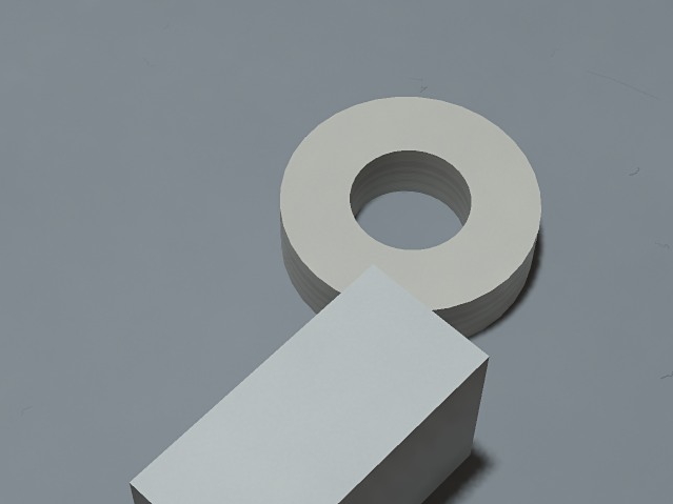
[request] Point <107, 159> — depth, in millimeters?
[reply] 442 millimetres
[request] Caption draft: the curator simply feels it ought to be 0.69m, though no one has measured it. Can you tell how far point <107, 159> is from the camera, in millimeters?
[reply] 442 millimetres
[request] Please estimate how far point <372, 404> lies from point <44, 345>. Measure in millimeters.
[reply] 106 millimetres
